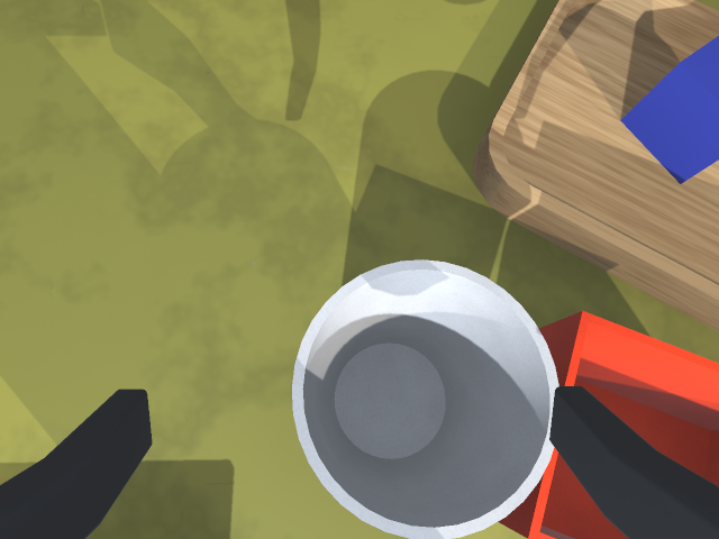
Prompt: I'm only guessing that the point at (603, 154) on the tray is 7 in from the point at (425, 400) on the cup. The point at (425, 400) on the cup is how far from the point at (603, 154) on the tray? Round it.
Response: 6 in

